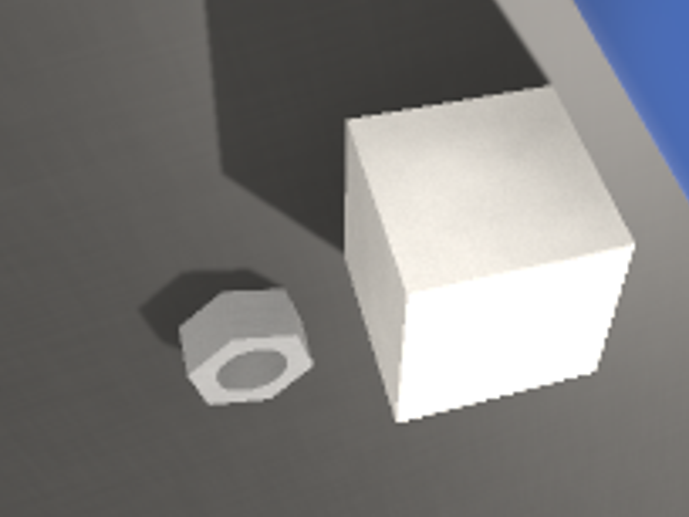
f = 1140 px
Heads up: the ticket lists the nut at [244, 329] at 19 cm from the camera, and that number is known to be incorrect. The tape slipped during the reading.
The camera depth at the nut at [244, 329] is 27 cm.
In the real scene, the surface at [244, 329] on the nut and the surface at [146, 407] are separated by 5 cm, point to point.
